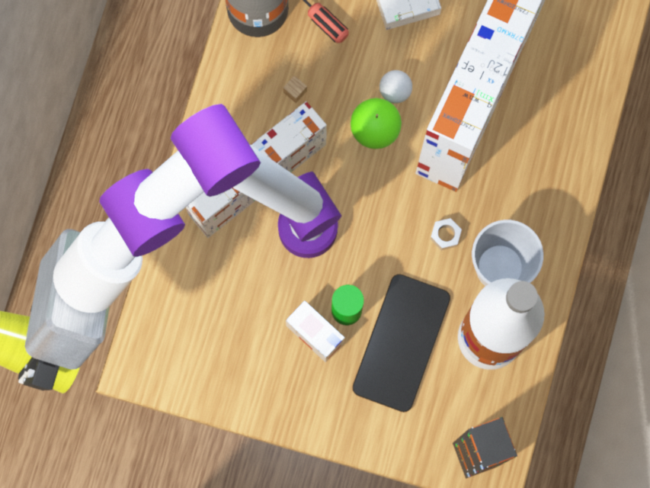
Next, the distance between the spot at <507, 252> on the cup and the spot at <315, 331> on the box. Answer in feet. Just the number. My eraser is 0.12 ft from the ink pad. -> 0.8
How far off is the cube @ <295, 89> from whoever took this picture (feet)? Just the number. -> 6.3
